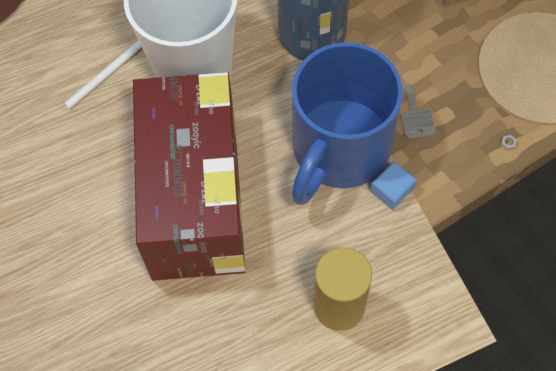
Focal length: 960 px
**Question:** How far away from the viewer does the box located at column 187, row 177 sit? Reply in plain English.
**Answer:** Relative to the camera, the box located at column 187, row 177 sits at a depth of 62.1 centimetres.

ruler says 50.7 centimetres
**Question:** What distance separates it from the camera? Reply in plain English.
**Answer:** Seen from the camera, the box located at column 187, row 177 lies at a depth of 50.7 centimetres.

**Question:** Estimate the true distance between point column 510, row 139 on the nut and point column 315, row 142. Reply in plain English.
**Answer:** Measured point to point, point column 510, row 139 on the nut and point column 315, row 142 are 13.5 centimetres apart.

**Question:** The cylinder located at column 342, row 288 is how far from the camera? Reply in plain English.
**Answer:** Seen from the camera, the cylinder located at column 342, row 288 lies at a depth of 48.5 centimetres.

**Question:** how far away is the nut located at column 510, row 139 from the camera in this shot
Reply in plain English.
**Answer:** The nut located at column 510, row 139 is at a depth of 57.9 centimetres.

